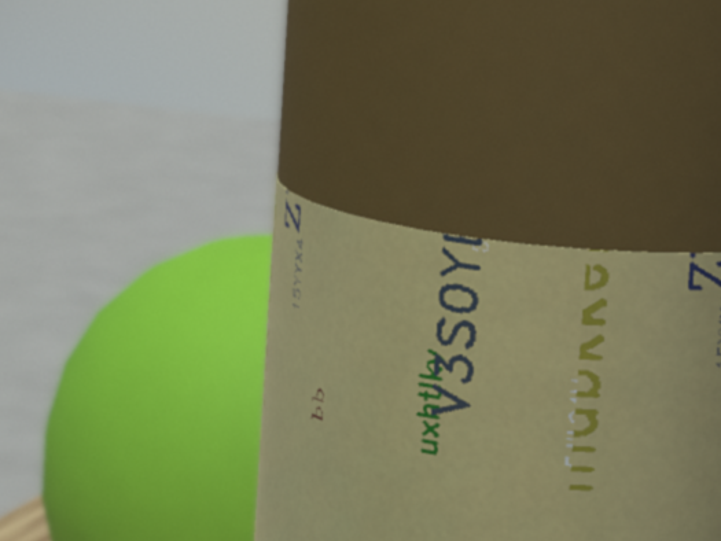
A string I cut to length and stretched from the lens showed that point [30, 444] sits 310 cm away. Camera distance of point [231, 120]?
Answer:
484.7 cm.
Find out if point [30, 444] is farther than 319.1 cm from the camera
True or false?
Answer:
False.
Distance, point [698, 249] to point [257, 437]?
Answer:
It comes to 18.4 cm.
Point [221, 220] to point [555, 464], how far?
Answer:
383.9 cm
